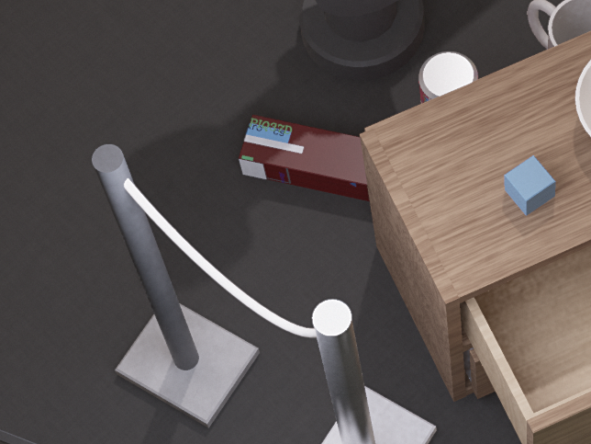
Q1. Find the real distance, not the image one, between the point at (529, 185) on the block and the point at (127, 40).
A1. 0.55 m

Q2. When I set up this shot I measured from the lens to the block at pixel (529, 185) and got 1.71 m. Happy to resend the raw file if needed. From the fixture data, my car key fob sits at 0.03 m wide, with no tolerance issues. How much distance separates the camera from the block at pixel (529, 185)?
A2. 1.71 m

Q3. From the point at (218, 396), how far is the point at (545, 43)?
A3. 0.45 m

